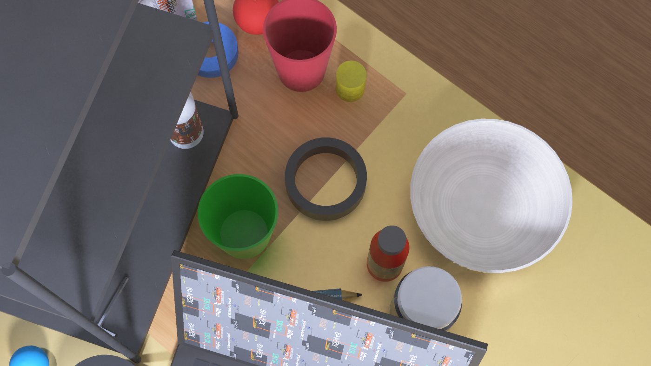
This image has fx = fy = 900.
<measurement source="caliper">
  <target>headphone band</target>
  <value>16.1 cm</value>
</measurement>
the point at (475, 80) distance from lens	217.2 cm.
